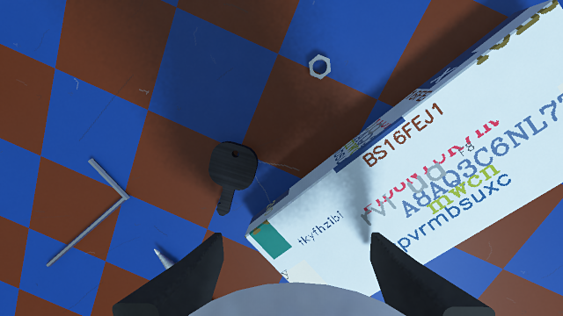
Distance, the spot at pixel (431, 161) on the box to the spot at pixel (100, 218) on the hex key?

0.184 m.

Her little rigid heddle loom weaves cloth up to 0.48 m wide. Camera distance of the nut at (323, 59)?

0.122 m.

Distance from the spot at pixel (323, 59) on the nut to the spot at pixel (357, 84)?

0.021 m.

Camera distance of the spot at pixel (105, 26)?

0.132 m.

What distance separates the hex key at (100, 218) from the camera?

0.16 m.

